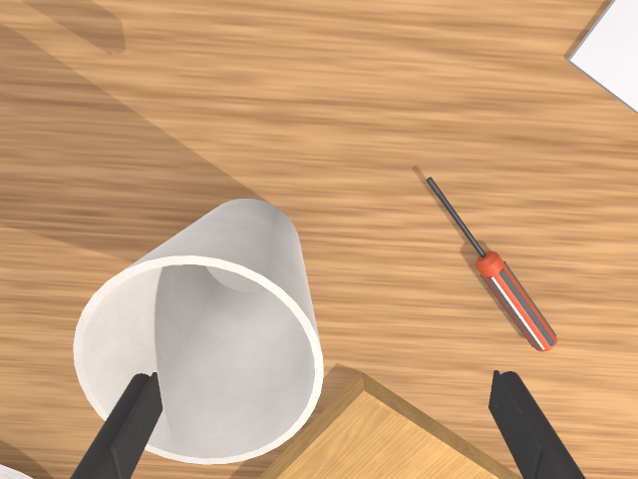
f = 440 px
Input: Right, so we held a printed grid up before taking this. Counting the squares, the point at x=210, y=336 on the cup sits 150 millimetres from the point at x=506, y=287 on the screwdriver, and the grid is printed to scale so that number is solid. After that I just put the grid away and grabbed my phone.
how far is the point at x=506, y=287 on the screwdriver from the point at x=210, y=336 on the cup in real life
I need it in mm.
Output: 150 millimetres.
